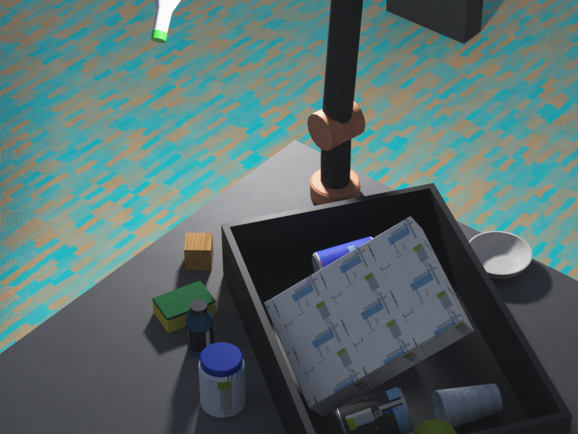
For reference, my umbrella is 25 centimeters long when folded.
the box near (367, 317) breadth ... 29 centimeters.
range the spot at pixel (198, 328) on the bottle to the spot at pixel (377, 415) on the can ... 36 centimeters.
